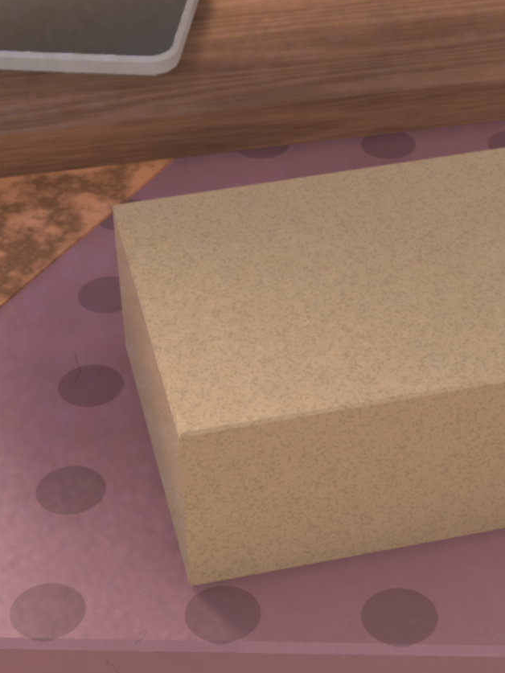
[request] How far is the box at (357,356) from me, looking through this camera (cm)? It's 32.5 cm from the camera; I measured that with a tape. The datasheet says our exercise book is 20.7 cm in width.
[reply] 32.5 cm
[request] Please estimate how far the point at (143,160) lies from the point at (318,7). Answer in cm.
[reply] Roughly 7.7 cm
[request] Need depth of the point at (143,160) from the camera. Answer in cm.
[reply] Roughly 45.3 cm
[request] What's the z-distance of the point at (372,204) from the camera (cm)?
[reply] Roughly 36.5 cm
